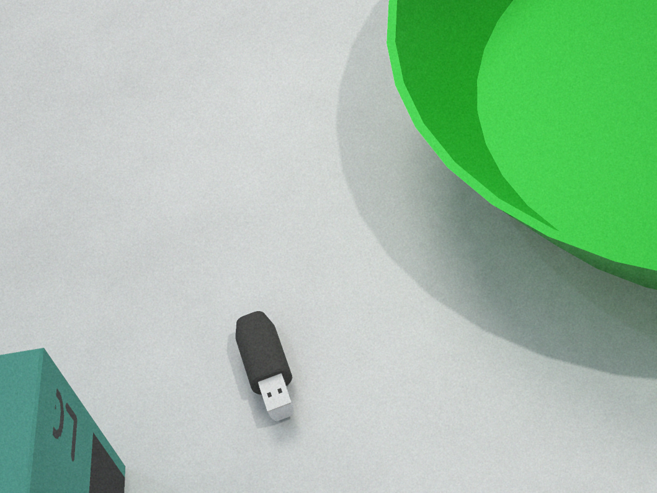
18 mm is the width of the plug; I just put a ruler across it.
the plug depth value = 530 mm.
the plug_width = 18 mm.
